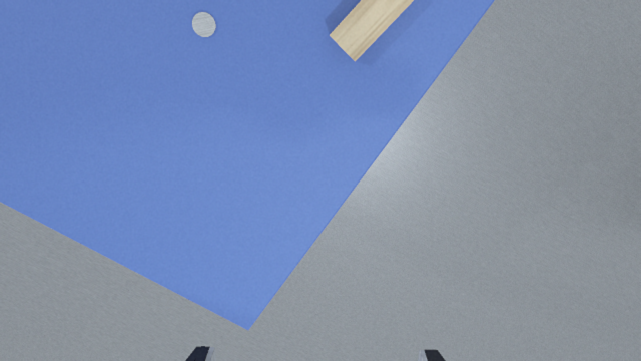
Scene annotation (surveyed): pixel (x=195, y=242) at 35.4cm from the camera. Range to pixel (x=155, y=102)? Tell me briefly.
Seen from the camera, pixel (x=155, y=102) lies at a depth of 31cm.

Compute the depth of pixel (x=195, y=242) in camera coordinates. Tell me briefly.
The distance from the camera to pixel (x=195, y=242) is 35.4cm.

